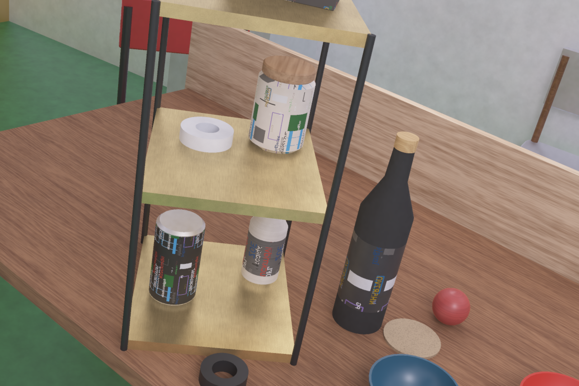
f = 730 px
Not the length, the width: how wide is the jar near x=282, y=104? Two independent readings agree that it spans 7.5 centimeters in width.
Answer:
7.5 centimeters.
